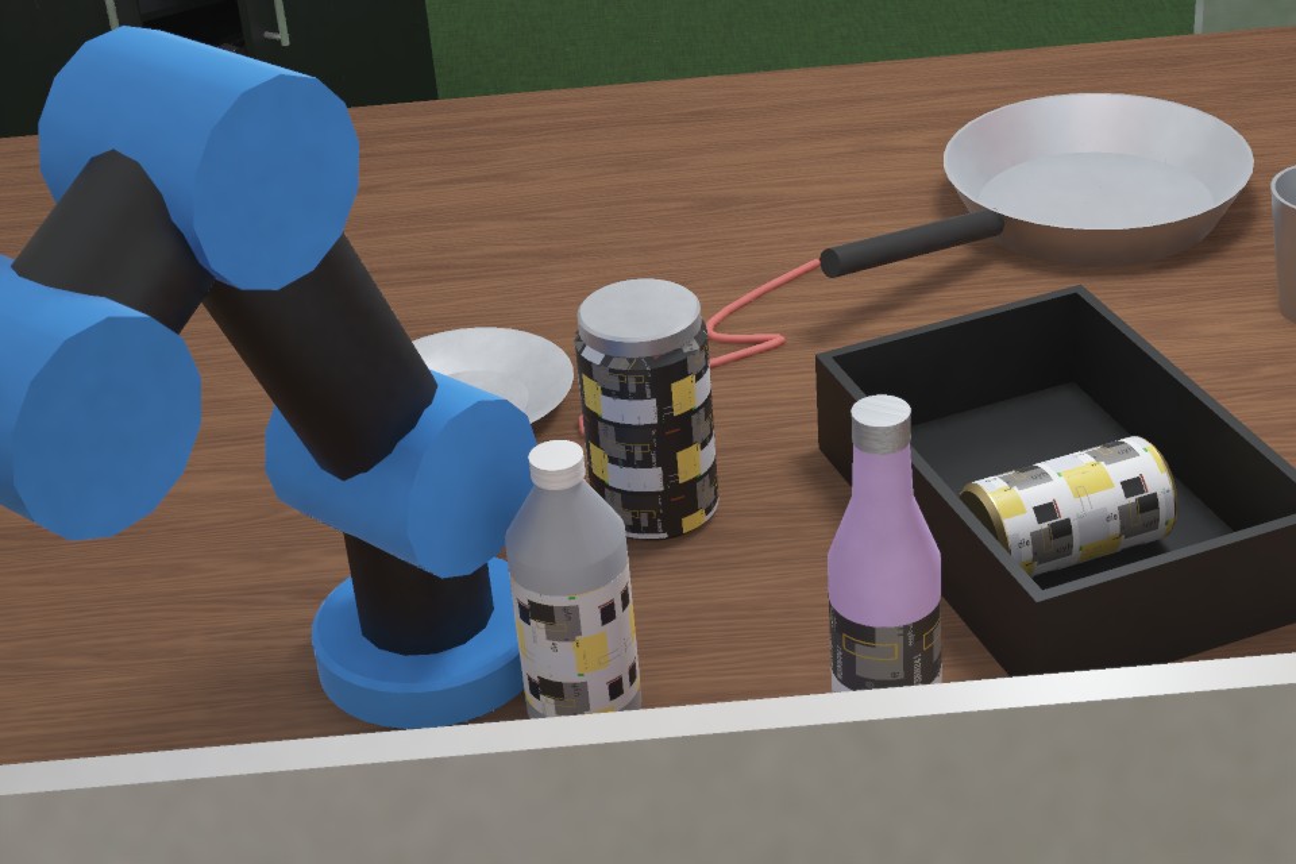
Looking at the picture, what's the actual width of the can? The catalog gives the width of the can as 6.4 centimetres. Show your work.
Physical size ≈ 6.4 cm (as stated)
There's nothing to calculate: the width is 6.4 cm.
